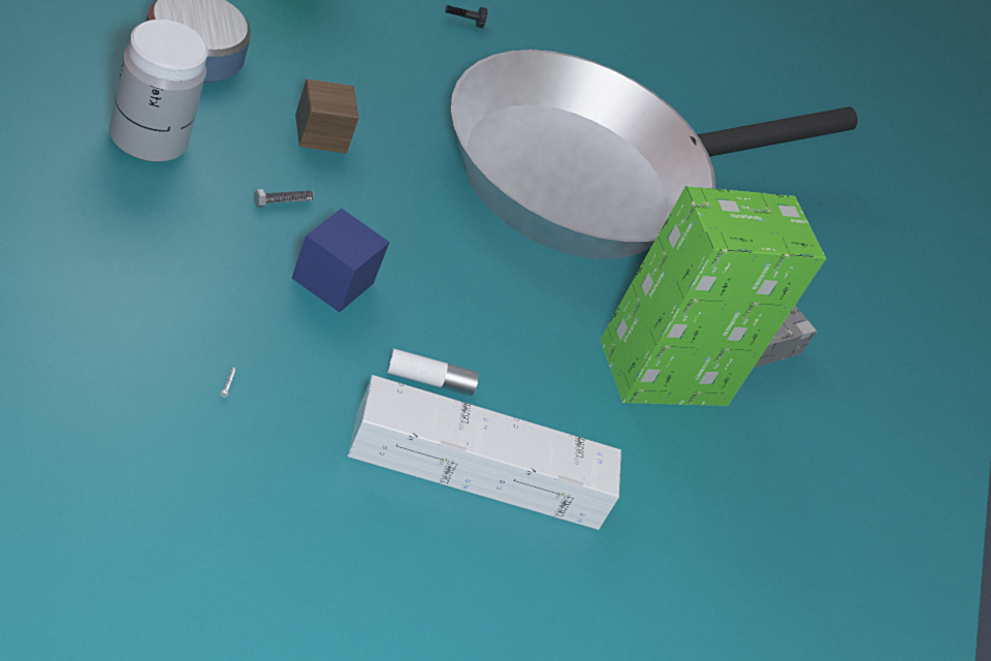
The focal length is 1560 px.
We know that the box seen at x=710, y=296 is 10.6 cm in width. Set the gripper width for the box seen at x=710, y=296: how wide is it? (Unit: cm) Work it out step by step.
Actual size ≈ 10.6 cm (given)
No estimate is needed, so the answer is 10.6 cm.
